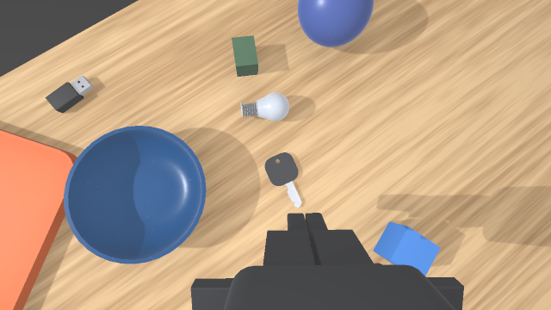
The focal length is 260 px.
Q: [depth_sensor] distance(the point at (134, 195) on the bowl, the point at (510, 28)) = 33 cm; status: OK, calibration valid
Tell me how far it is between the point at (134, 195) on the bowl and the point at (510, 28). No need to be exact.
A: I get 33 cm.
